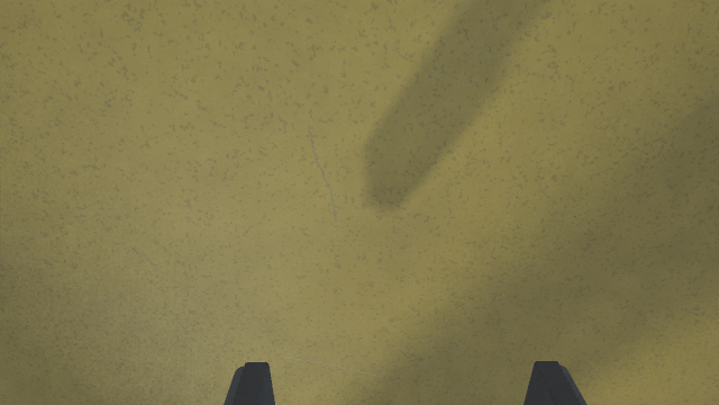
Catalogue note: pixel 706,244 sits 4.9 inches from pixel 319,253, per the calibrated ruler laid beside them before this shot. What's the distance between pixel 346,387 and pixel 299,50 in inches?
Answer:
Straight line: 5 inches.
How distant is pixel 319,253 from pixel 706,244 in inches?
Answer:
I get 4.9 inches.
